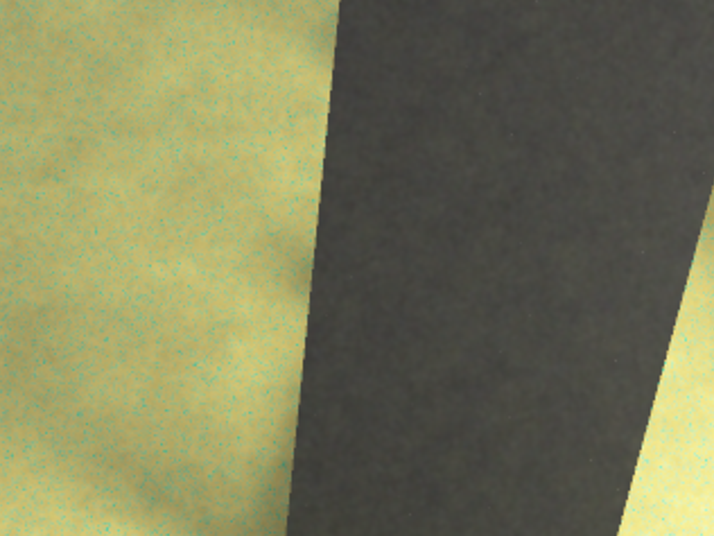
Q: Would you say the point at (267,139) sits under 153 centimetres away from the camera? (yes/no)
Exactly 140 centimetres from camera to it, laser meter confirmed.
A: Yes.
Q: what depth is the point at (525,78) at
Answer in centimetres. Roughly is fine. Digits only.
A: 96
